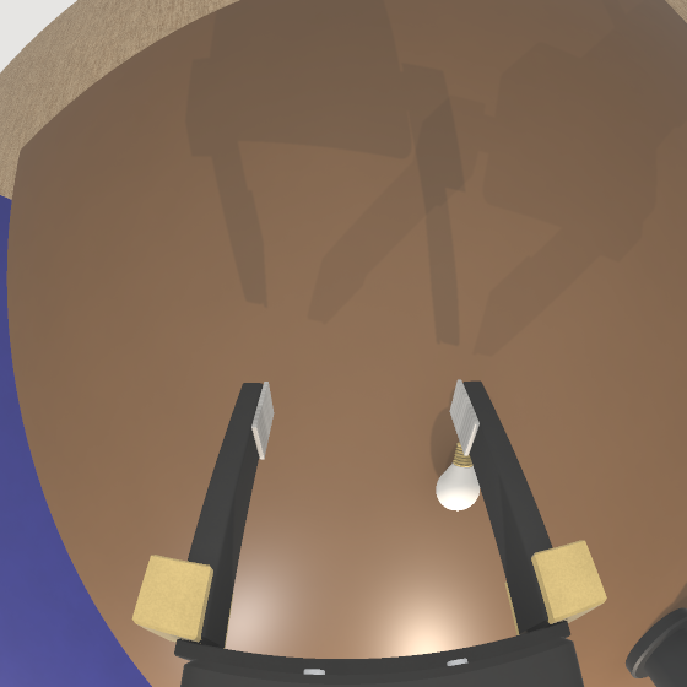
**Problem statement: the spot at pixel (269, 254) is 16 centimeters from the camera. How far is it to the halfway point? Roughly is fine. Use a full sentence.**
Going by the figure you gave, it's 8 centimeters.

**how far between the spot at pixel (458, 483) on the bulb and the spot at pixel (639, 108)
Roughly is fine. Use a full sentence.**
Measured in 3D, the distance from the spot at pixel (458, 483) on the bulb to the spot at pixel (639, 108) is 27 centimeters.

